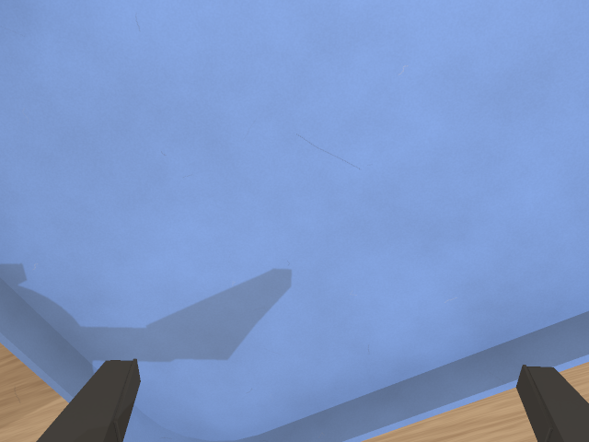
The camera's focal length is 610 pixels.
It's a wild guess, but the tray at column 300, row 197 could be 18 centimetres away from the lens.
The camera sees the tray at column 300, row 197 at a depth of 25 centimetres.
